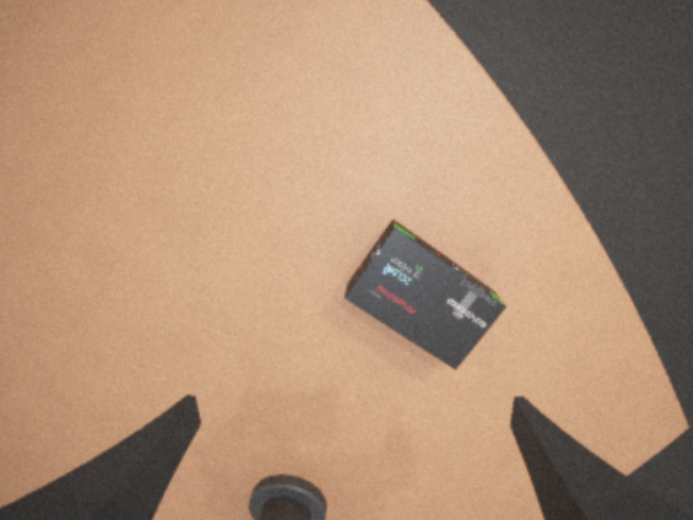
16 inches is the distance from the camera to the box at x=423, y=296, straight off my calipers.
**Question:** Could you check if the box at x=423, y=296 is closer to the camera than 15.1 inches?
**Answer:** no

